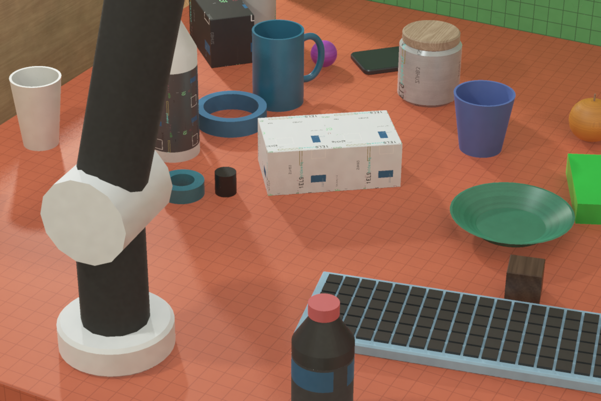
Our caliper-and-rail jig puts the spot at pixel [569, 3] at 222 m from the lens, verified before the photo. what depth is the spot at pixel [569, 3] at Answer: That 222 m doesn't fit this picture. I'd estimate 222 centimetres.
